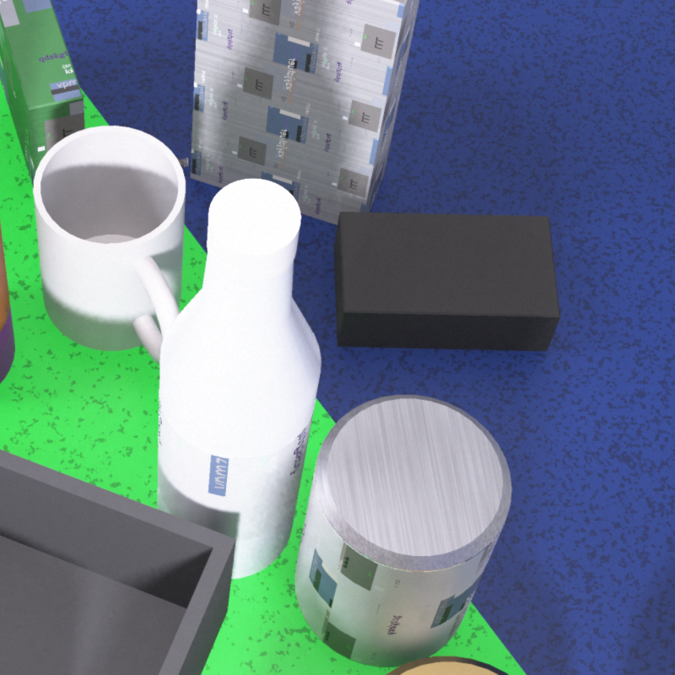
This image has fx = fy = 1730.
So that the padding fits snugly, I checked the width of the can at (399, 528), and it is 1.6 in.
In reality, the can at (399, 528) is 1.6 in wide.
